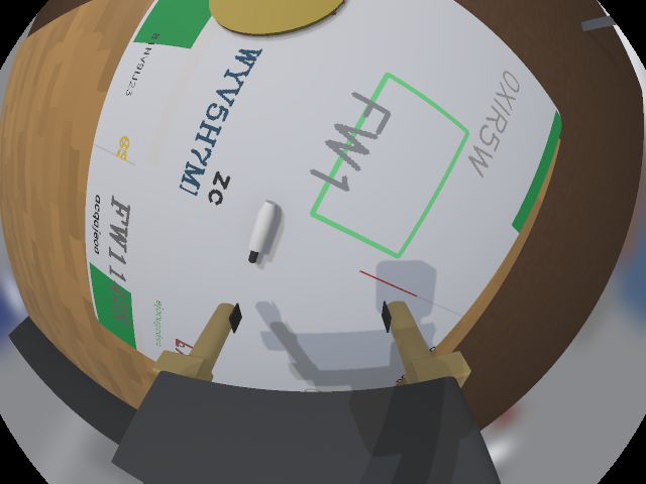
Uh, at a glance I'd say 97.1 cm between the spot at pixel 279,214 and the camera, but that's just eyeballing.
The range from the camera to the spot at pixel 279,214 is 14.2 cm.
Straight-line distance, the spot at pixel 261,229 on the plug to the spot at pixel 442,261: 13.2 cm.
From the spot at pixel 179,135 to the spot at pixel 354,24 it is 13.6 cm.
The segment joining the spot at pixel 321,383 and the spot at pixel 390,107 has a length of 25.1 cm.
